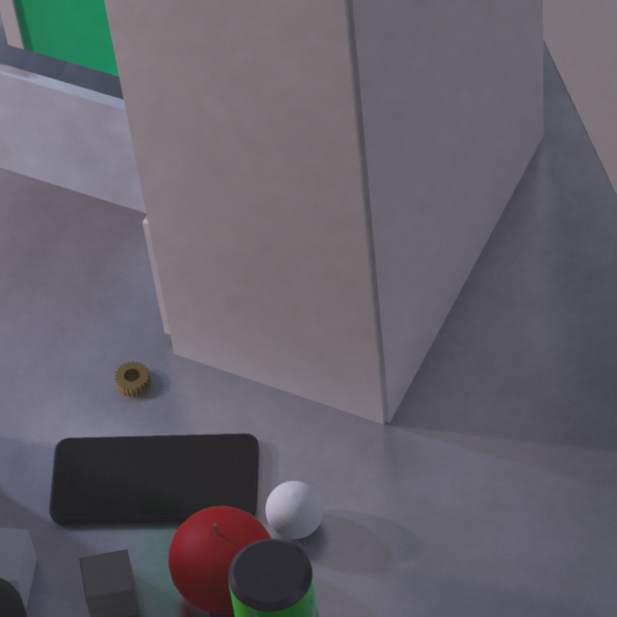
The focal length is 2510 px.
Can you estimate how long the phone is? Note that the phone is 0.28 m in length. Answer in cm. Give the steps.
Actual size = 28.0 cm, as given
So the length is 28.0 cm.
